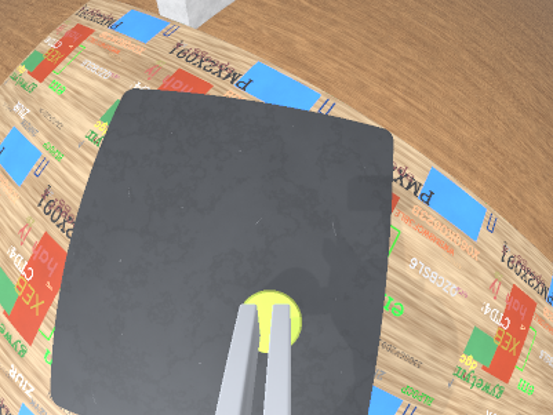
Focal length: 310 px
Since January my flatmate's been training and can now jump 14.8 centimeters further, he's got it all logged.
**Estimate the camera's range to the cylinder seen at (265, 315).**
17.6 centimeters

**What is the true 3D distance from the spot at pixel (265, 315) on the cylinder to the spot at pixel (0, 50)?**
209.9 centimeters

